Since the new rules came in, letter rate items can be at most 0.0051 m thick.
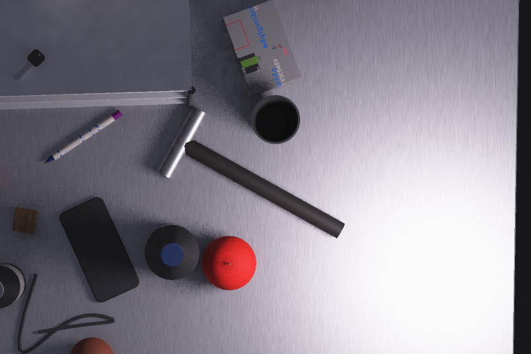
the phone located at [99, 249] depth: 2.87 m.
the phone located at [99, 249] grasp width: 0.07 m.
